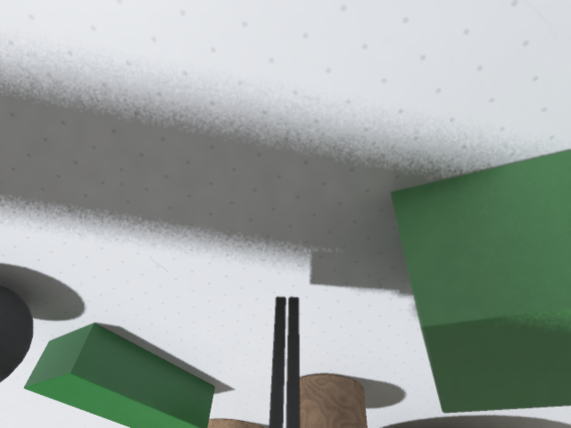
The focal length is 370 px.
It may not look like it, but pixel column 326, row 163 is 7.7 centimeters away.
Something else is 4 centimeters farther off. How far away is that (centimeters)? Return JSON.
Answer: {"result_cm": 11.7}
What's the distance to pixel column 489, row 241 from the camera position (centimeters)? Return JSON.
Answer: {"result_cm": 6.4}
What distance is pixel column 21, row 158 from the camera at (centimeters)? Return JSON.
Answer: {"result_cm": 8.1}
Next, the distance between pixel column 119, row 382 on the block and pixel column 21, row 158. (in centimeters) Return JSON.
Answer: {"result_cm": 8.7}
